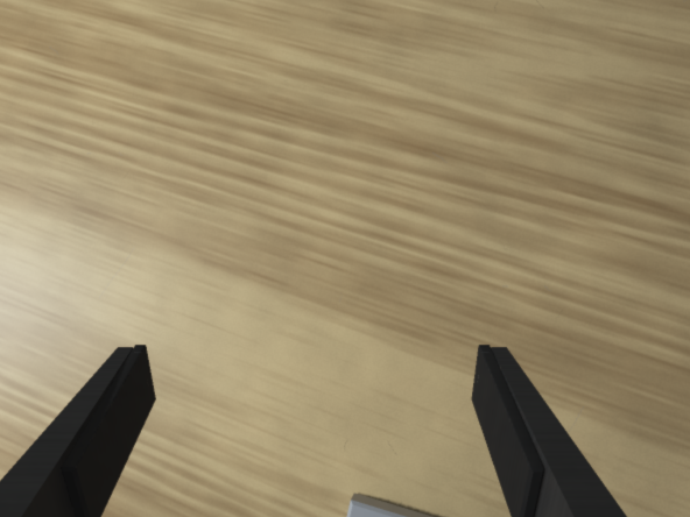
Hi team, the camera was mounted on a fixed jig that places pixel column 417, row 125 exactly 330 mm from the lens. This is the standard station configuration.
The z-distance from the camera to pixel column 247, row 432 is 310 mm.
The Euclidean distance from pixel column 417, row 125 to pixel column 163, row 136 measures 165 mm.
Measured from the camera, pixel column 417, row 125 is 330 mm away.
